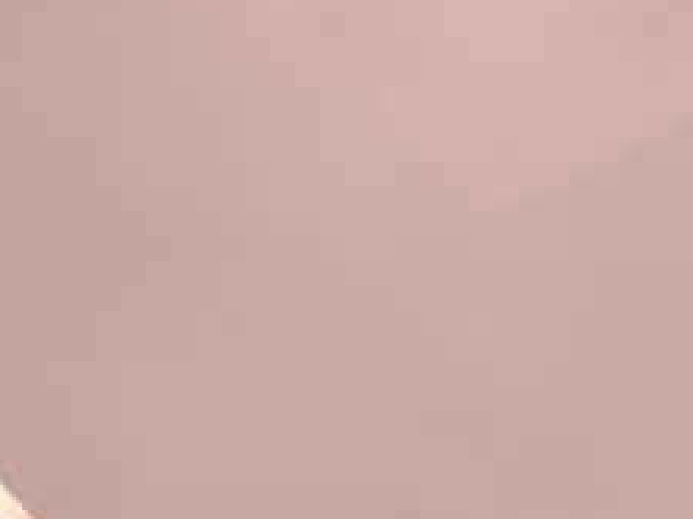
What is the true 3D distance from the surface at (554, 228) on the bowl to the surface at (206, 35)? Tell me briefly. Roughly 5 cm.
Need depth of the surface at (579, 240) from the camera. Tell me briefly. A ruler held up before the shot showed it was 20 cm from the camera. Using the given value, 20 cm.
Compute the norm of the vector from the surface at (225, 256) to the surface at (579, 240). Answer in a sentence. I get 5 cm.
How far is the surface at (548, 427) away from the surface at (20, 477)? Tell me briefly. 7 cm
